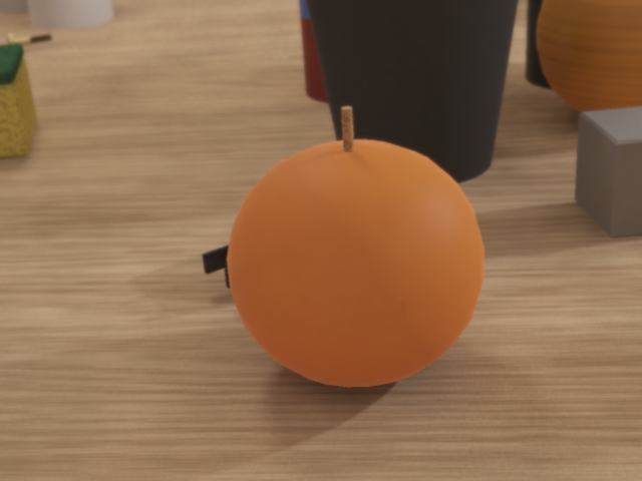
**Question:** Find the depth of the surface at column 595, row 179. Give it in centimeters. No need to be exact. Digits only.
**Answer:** 30

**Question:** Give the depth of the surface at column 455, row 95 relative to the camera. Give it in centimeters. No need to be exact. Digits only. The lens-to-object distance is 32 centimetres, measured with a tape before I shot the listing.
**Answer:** 32

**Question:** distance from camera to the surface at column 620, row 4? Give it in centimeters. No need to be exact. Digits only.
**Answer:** 35

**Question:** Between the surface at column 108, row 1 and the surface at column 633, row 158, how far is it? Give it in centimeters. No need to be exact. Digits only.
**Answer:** 50

